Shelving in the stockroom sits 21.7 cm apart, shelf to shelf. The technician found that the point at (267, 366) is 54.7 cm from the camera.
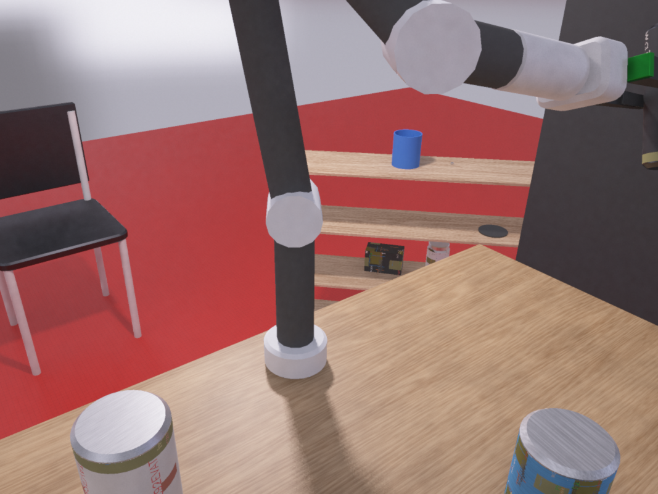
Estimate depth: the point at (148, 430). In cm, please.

35.3 cm

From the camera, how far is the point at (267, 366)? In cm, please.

54.7 cm

